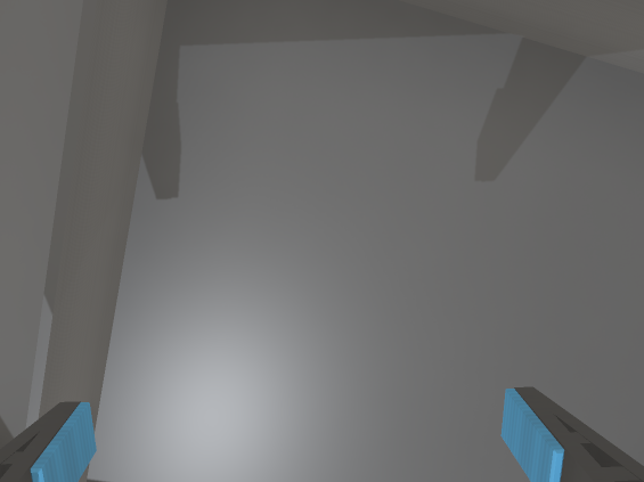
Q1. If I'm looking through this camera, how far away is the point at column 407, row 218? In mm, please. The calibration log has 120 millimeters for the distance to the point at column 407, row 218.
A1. 120 millimeters

